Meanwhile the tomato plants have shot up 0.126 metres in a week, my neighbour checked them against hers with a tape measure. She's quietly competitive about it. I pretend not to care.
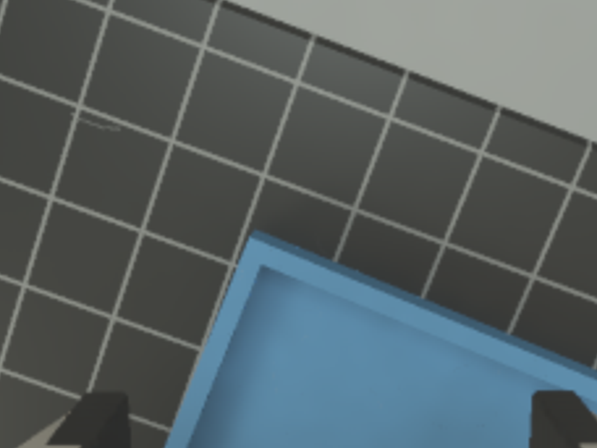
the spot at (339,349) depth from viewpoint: 0.195 metres
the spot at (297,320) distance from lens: 0.194 metres
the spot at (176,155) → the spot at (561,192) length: 0.095 metres
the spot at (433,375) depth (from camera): 0.194 metres
